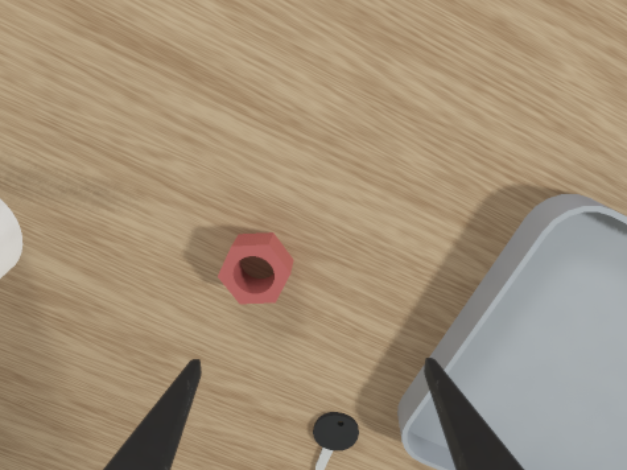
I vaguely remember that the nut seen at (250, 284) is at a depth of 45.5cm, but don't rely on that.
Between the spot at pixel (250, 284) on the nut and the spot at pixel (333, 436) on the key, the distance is 11.6cm.
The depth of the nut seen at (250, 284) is 23.1cm.
